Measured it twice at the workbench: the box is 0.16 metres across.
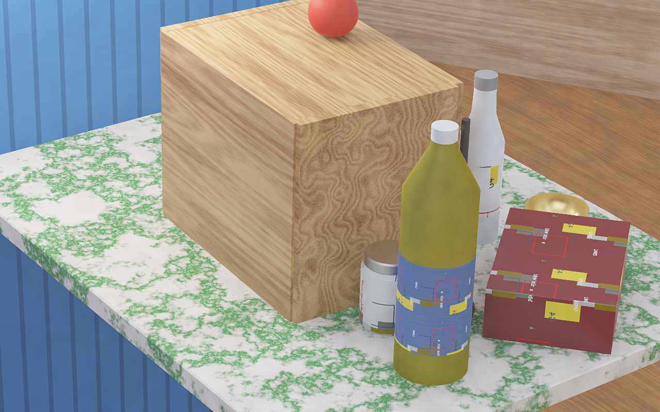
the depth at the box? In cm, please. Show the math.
Physical span = 16.0 cm (from the question)
Edges: (491, 270), (621, 288)
Span in the image = √((621 − 491)² + (288 − 270)²) = 131 px
Focal length ≈ 1930 px
Distance from the camera = focal length × physical span / span in the image = 1930 × 16.0 / 131 = 235.7 cm
